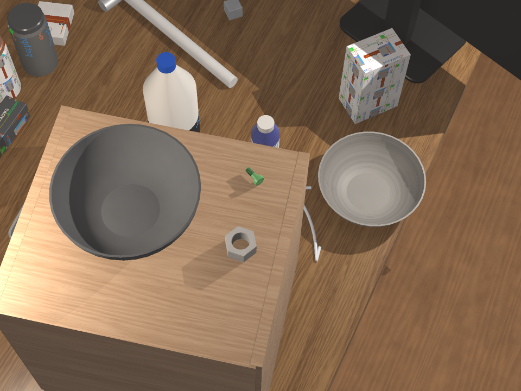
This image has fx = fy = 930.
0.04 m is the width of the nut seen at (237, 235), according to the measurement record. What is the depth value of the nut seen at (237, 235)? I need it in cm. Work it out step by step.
Real size: about 4.0 cm (as stated)
Edge pixels: (226, 246), (255, 241)
Apparent size = sqrt((255 - 226)^2 + (246 - 241)^2) = 29 px
Distance from the camera = focal length * real size / apparent size = 930 * 4.0 / 29 = 128.3 cm
